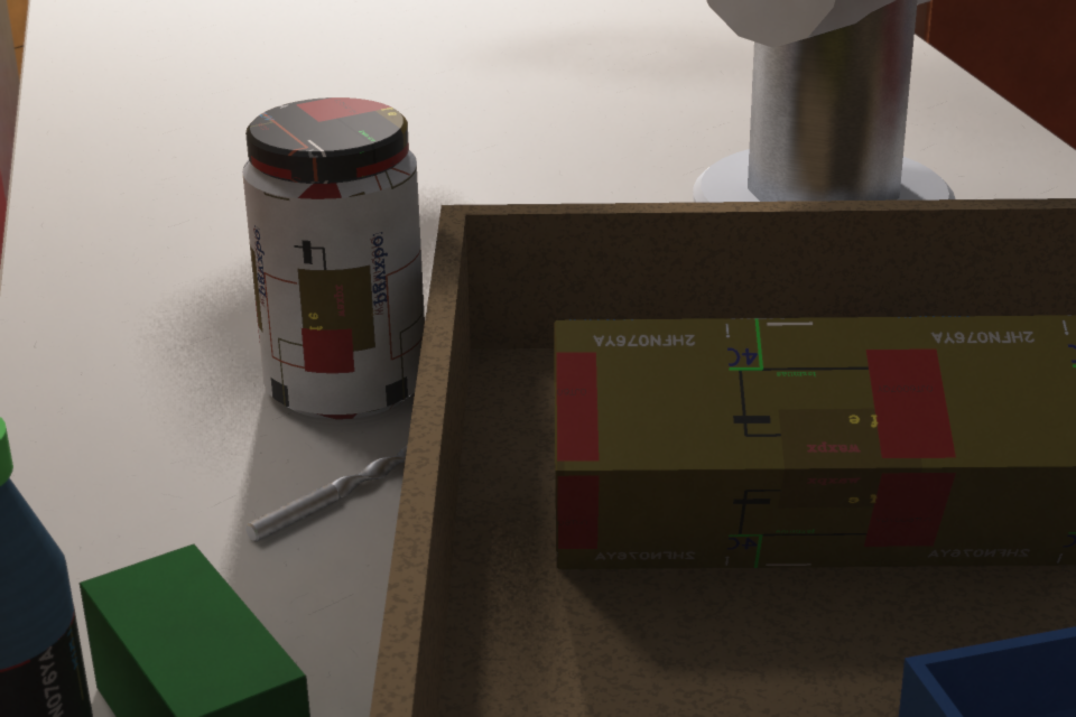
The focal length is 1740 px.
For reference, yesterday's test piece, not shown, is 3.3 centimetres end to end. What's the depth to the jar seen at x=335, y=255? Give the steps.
True size ≈ 14.7 cm
Edge pixels: (325, 97), (345, 418)
Size in pixels = √((345 − 325)² + (418 − 97)²) = 322 px
Distance from the camera = focal length × true size / size in pixels = 1740 × 14.7 / 322 = 79.4 cm
